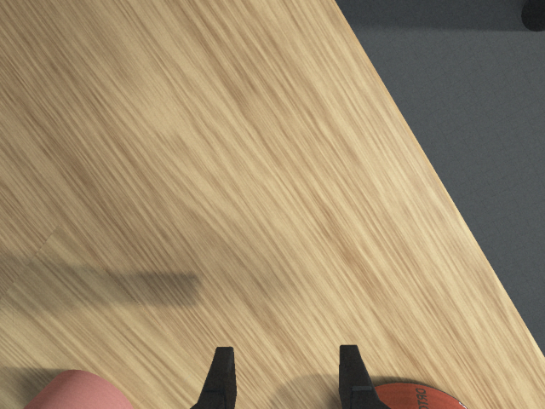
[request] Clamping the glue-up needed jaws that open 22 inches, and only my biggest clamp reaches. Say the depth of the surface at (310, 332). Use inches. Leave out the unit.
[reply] 8.7
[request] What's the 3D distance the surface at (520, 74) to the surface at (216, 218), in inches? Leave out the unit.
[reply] 37.6
